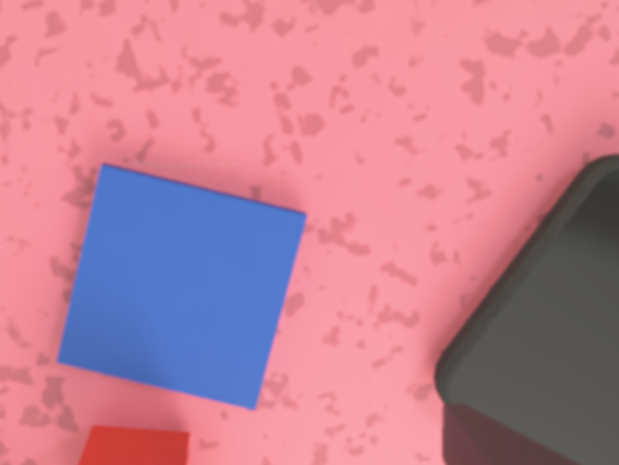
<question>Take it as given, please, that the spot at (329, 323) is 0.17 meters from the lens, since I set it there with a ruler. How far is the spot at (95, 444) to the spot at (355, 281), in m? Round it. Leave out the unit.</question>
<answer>0.06</answer>
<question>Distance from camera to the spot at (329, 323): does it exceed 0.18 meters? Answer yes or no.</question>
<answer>No</answer>
